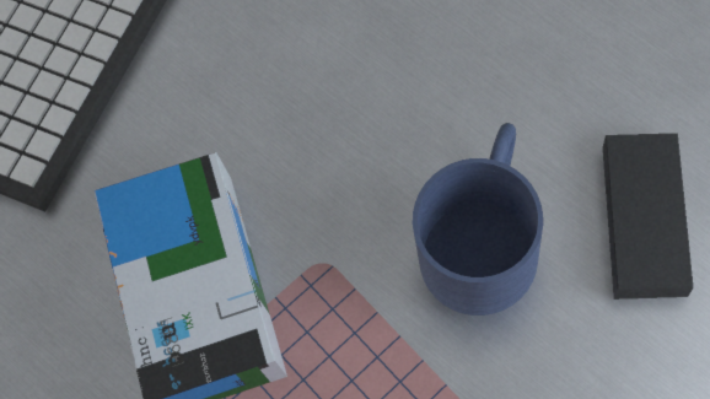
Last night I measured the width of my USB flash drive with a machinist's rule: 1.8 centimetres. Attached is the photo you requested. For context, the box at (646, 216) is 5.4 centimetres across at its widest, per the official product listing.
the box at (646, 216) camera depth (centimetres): 83.7
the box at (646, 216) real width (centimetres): 5.4
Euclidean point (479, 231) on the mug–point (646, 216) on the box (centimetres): 11.8
